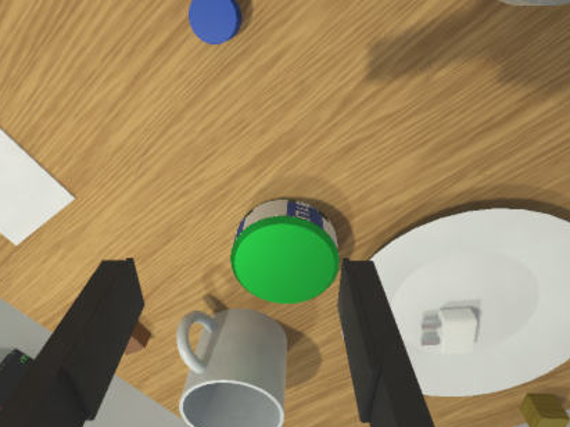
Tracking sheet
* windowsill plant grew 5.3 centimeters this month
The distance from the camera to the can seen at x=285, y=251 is 26.9 centimeters.
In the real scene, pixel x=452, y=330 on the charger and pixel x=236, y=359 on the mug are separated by 19 centimeters, point to point.
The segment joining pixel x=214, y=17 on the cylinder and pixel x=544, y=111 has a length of 22.3 centimeters.
